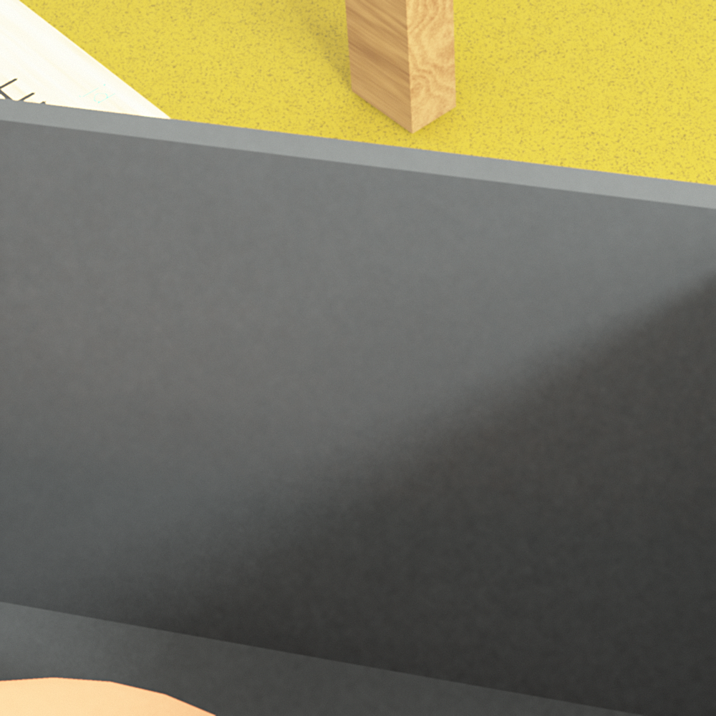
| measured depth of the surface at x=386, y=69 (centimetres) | 199.8 |
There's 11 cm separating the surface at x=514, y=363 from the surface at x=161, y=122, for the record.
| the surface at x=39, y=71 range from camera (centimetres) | 86.1 |
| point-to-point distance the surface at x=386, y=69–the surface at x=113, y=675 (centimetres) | 141.9 |
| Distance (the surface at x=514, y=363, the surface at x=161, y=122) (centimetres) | 11 |
